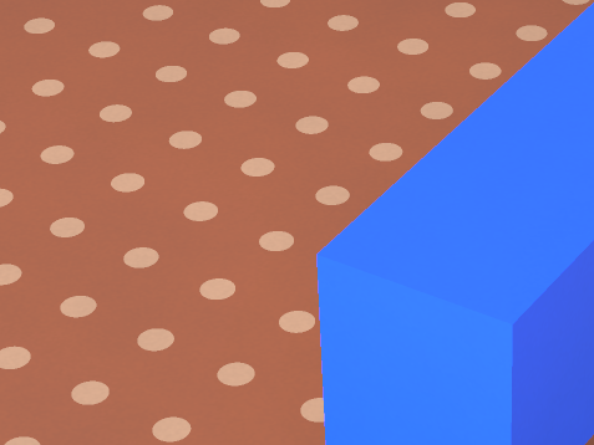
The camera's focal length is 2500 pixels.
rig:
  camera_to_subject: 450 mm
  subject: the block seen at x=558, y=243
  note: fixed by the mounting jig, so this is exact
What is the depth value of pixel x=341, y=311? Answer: around 454 mm
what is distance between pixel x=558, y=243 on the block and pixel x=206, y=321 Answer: around 94 mm
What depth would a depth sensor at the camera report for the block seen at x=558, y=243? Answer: 450 mm
